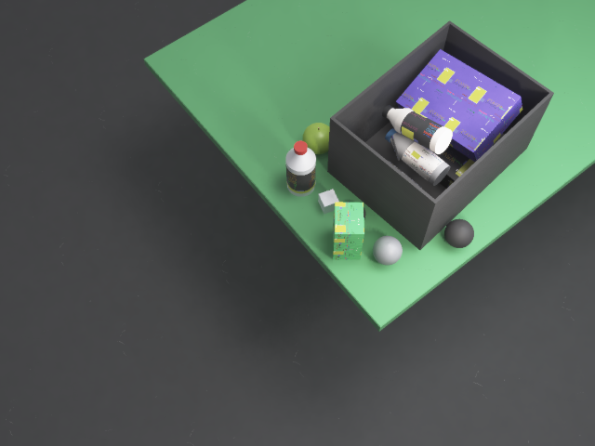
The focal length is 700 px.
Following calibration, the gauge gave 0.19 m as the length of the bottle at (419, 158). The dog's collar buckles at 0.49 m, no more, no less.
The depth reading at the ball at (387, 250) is 1.81 m.
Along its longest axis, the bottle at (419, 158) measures 0.19 m.
